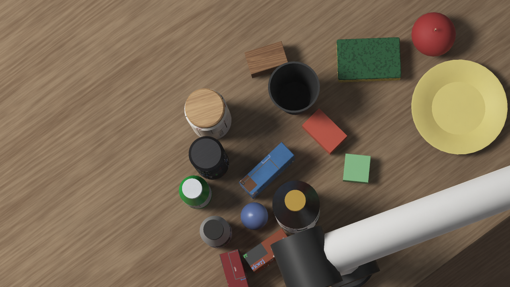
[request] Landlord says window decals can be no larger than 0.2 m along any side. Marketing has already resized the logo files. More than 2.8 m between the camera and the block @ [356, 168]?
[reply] no
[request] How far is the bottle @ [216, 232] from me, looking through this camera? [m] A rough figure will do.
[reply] 2.3
